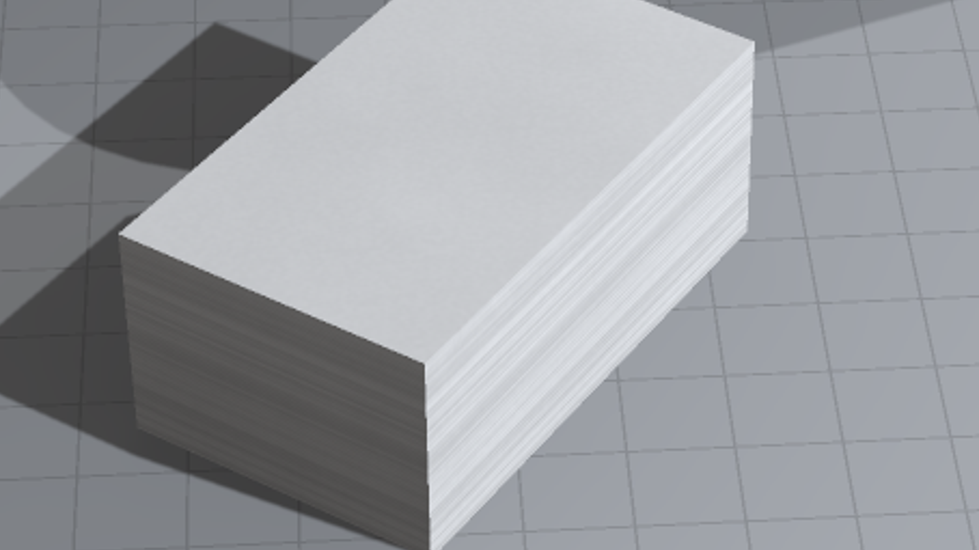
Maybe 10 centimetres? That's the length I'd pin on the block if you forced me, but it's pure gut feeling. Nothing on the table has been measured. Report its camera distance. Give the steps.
Physical span ≈ 7.3 cm
Opposite edges: (213, 460), (651, 5)
Span in pixels = √((651 − 213)² + (460 − 5)²) = 632 px
Focal length ≈ 3810 px
Distance = focal length × physical span / span in pixels = 3810 × 7.3 / 632 = 44.0 cm
